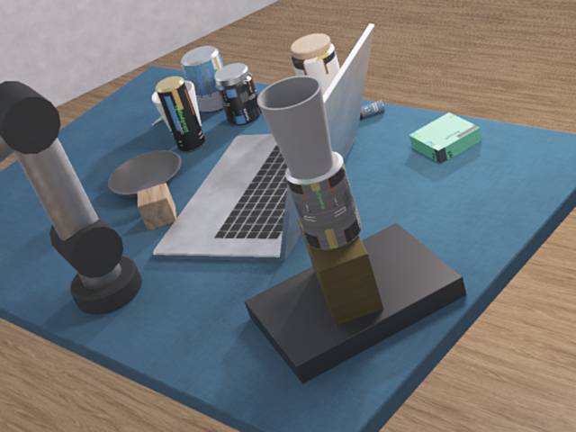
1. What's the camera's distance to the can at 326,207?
~131 cm
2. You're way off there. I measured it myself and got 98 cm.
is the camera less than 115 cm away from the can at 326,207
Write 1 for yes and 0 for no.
1
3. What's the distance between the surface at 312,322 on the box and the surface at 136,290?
~25 cm
